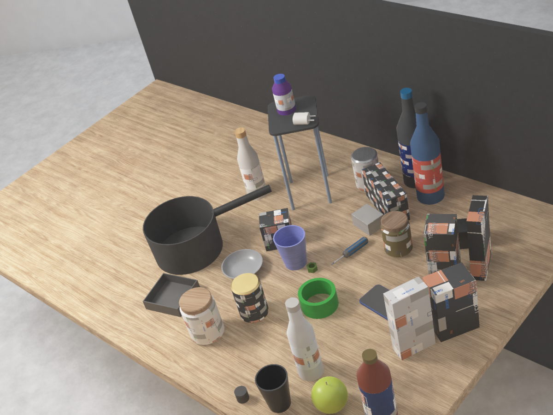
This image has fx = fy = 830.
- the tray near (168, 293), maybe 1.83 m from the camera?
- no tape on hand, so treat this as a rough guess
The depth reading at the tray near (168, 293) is 2.21 m.
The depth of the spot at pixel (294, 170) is 2.52 m.
